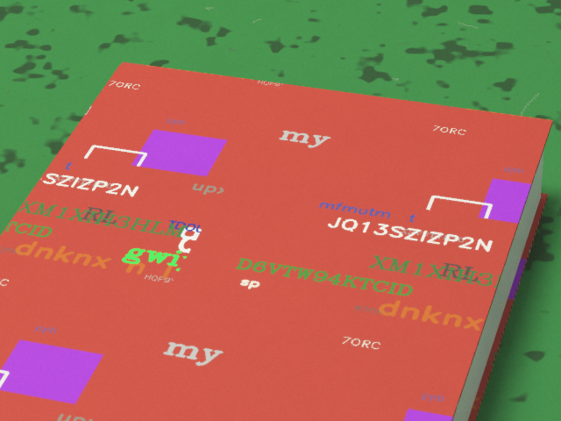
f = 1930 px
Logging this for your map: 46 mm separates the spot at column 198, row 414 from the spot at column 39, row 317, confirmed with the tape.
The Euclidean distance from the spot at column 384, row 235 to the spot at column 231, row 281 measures 36 mm.
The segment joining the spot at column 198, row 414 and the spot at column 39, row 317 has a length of 46 mm.
